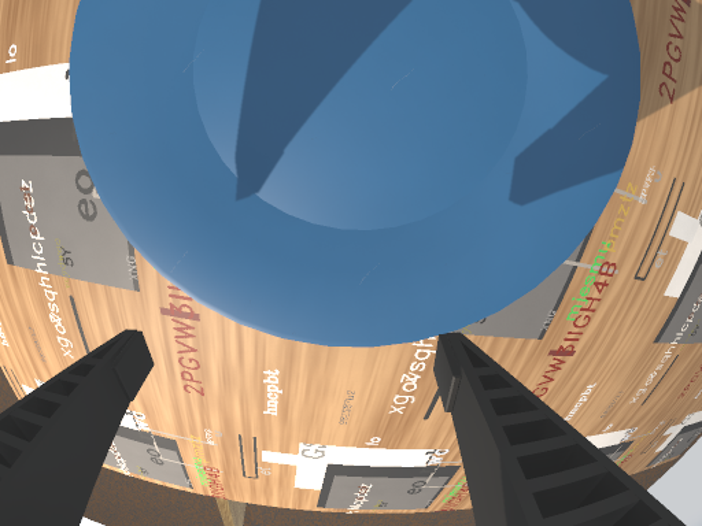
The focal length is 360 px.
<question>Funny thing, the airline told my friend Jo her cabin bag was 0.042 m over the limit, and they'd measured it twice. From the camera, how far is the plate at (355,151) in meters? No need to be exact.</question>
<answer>0.13 m.</answer>
